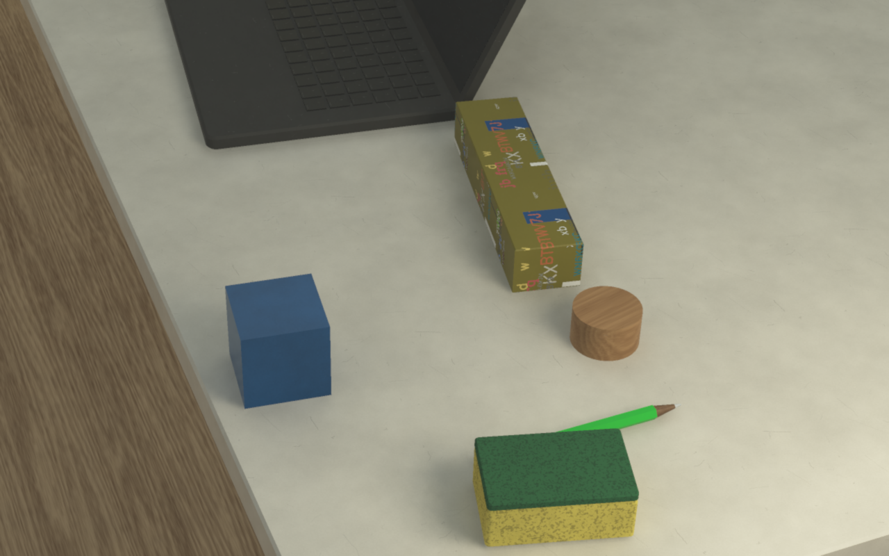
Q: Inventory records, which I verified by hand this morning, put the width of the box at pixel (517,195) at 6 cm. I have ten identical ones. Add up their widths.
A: 60 cm.
